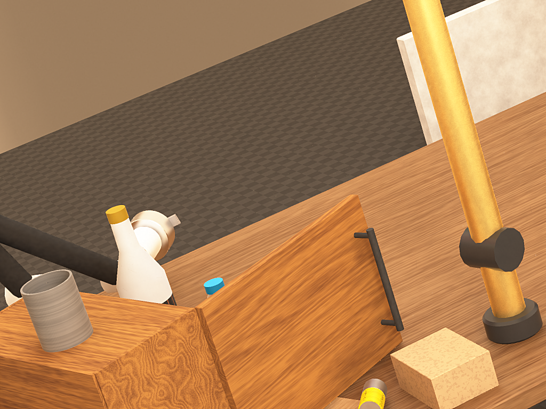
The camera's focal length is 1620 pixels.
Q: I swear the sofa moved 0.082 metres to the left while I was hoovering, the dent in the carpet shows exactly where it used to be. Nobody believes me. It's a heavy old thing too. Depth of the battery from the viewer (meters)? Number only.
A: 2.2
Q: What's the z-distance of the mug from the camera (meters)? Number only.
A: 2.1
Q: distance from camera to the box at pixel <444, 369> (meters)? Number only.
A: 2.1
